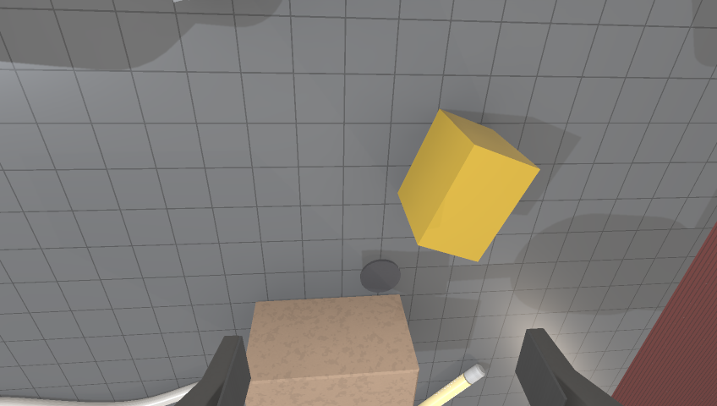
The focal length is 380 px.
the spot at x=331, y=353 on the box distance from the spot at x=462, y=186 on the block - 0.09 meters
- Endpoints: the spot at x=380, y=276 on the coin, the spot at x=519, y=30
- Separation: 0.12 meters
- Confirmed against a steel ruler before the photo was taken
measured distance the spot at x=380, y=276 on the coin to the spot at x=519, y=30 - 0.12 meters
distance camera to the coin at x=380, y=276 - 0.19 meters
